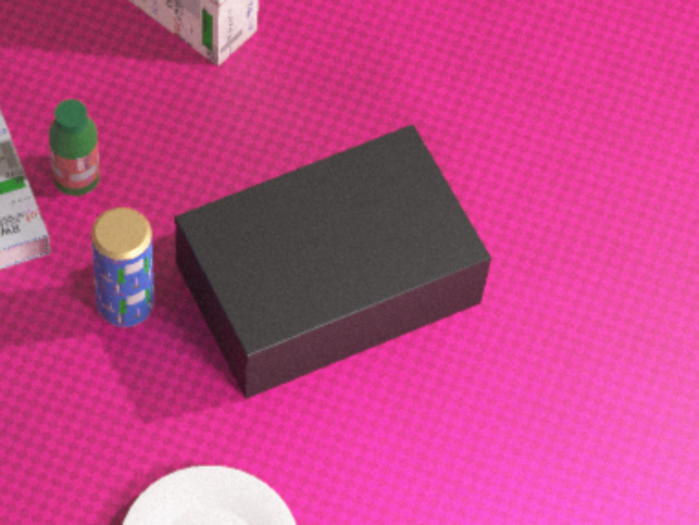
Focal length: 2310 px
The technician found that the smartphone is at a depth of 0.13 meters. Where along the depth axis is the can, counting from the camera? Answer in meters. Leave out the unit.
2.04
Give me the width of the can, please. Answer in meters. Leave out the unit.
0.05
